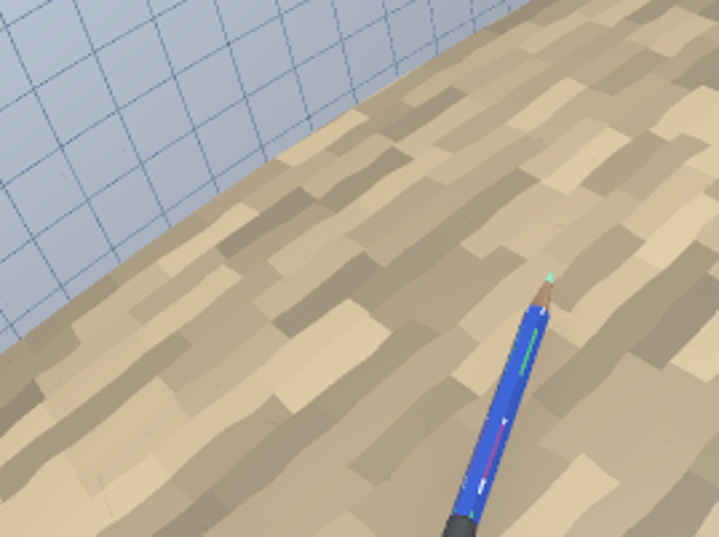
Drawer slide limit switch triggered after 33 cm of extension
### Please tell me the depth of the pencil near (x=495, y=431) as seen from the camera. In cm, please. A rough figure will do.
Around 24 cm

